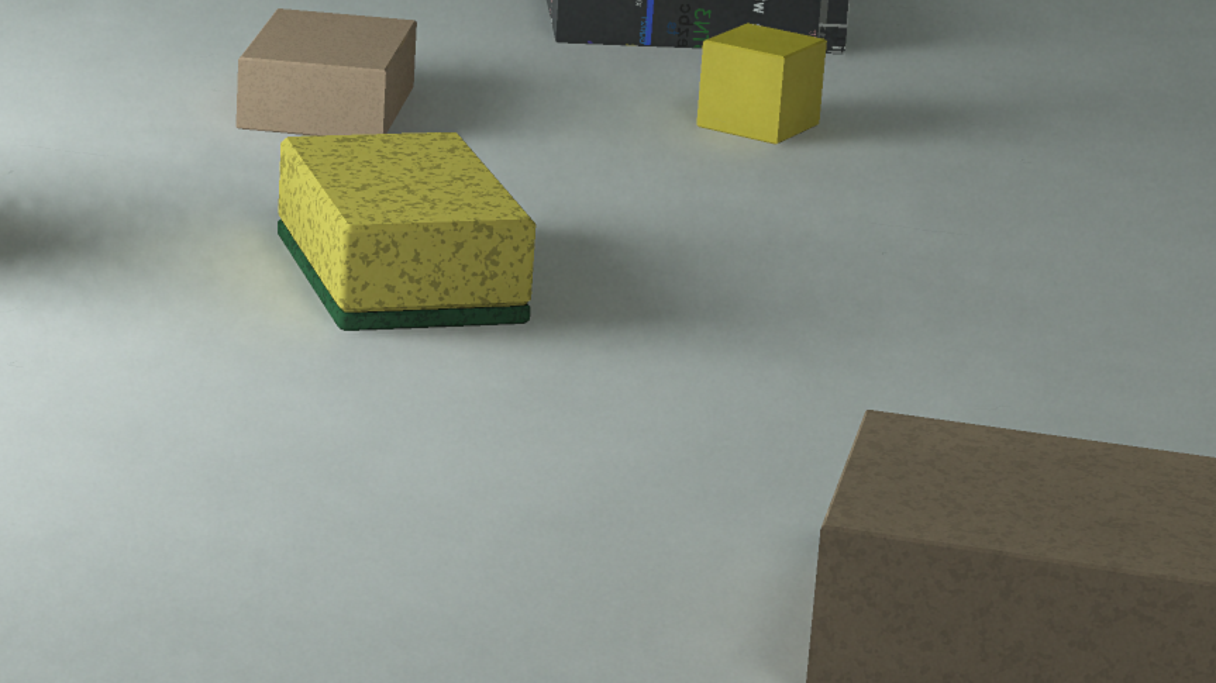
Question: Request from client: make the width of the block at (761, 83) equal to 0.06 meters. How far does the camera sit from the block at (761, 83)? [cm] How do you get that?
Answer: True size ≈ 4.7 cm
Opposite edges: (701, 78), (822, 89)
Apparent size = √((822 - 701)² + (89 - 78)²) = 121 px
Focal length ≈ 3450 px
Distance from the camera = focal length · true size / apparent size = 3450 · 4.7 / 121 = 134.0 cm
